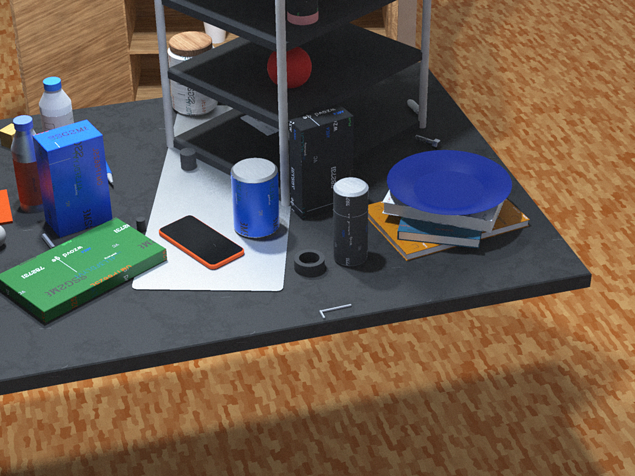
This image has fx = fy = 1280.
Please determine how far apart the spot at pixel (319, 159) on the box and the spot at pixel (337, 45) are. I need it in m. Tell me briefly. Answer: Approximately 0.32 m.
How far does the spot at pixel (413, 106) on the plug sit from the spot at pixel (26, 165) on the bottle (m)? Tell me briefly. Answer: approx 0.74 m
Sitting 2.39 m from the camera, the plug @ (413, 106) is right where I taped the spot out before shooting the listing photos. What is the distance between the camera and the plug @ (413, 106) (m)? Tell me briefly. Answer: It's 2.39 m away.
